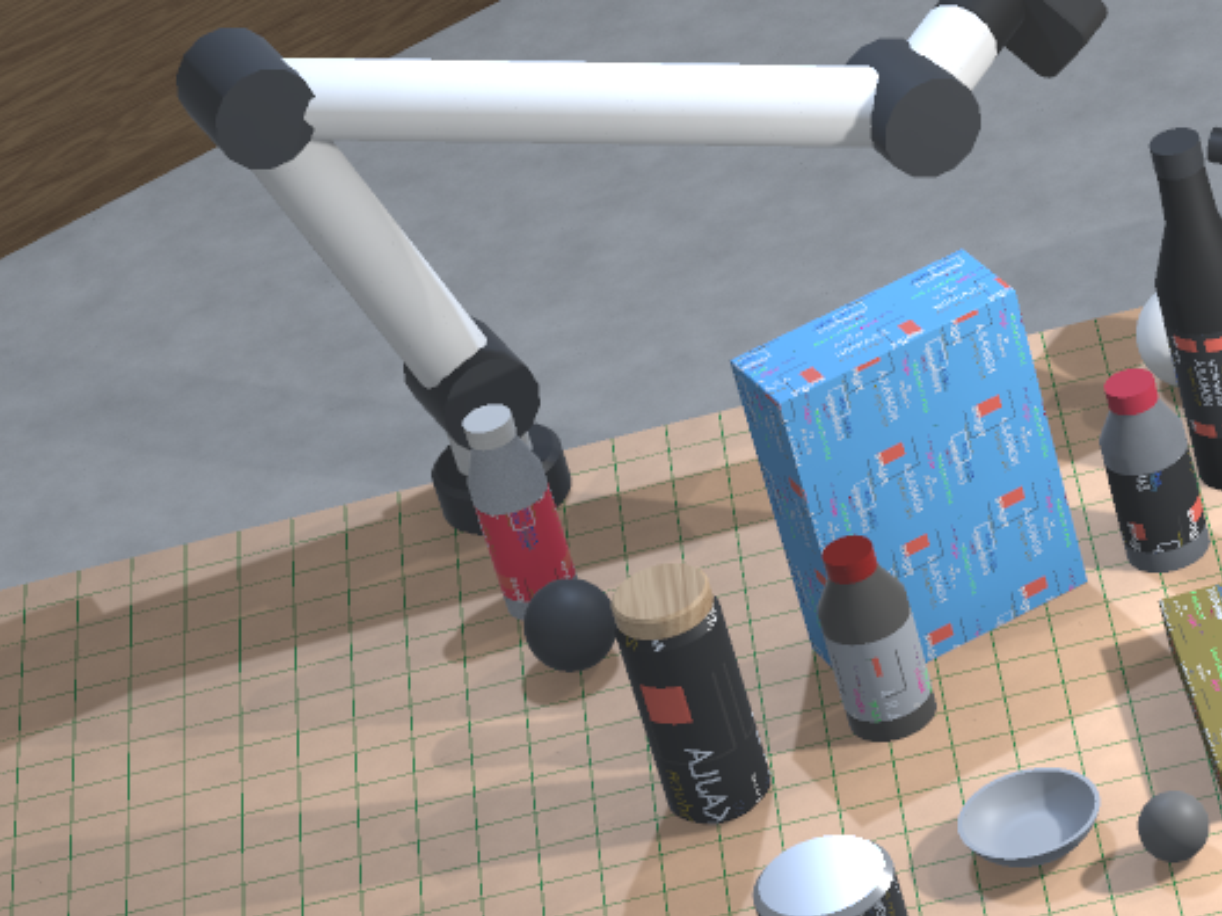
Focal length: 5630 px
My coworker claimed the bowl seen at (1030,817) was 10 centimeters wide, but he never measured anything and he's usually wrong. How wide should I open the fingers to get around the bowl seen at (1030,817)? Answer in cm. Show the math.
Depth ≈ 316.8 cm
Edge pixels: (958, 817), (1095, 817)
Size in the image = 1095 - 958 = 137 px
Actual size = depth * size in the image / focal length = 316.8 * 137 / 5630 = 7.7 cm
